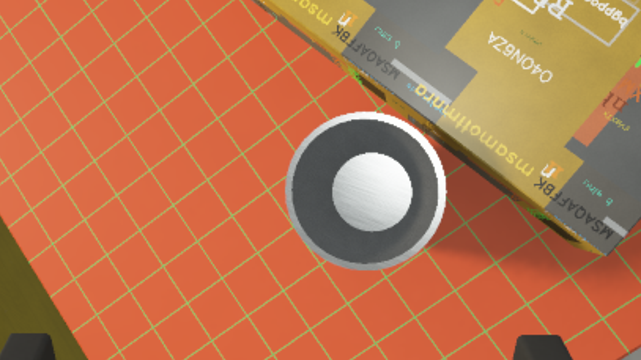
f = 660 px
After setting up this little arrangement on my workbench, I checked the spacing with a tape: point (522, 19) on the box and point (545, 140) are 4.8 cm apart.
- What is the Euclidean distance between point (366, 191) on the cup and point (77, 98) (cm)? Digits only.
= 15.9
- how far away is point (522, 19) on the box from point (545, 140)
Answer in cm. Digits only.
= 4.8
